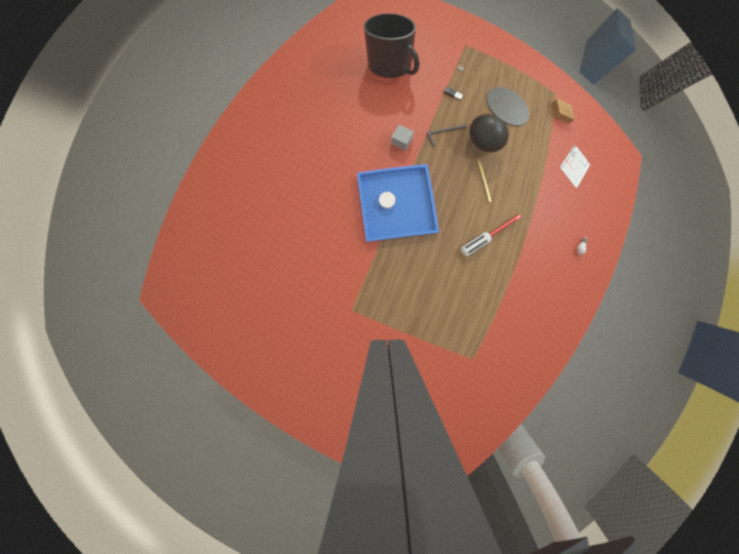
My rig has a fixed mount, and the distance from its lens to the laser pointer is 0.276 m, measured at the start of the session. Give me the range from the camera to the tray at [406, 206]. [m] ~0.372 m.
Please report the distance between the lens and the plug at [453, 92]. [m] ~0.343 m.
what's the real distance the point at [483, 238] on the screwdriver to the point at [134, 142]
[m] ~2.339 m.
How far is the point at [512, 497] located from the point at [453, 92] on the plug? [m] ~1.439 m.
